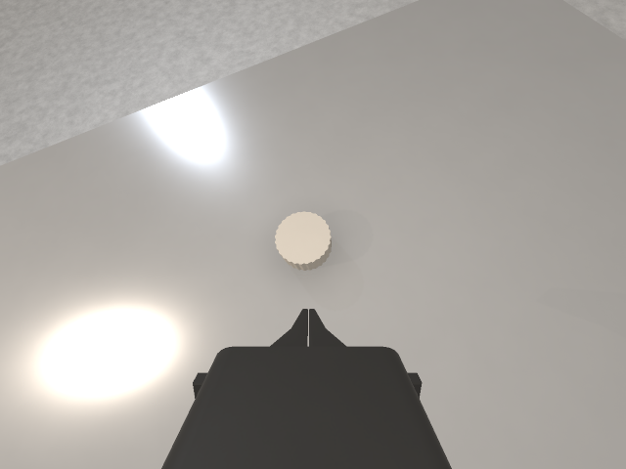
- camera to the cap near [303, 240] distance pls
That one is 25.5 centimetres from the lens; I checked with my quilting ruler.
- 25.5 centimetres
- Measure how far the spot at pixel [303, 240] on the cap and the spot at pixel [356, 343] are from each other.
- 11.4 centimetres
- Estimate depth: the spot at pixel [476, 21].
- 38.8 centimetres
